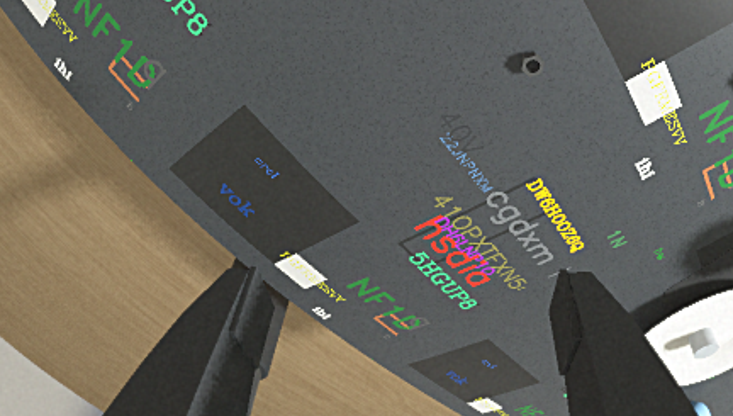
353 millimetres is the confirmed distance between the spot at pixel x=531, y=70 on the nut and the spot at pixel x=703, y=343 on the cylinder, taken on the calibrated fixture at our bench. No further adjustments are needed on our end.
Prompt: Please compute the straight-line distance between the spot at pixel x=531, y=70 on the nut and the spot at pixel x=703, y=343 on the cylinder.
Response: 353 millimetres

